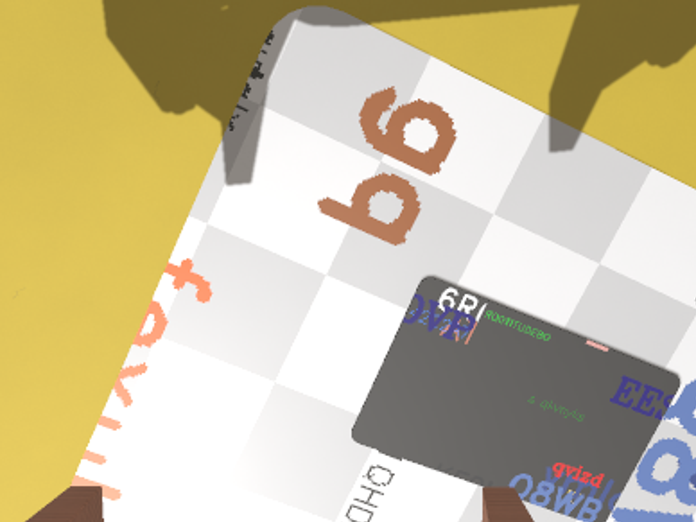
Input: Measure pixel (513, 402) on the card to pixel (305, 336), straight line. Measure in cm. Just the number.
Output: 6
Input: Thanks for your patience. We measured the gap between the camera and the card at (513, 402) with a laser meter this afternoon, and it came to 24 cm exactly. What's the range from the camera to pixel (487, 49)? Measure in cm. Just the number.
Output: 21
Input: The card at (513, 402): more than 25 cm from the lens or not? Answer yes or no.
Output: no
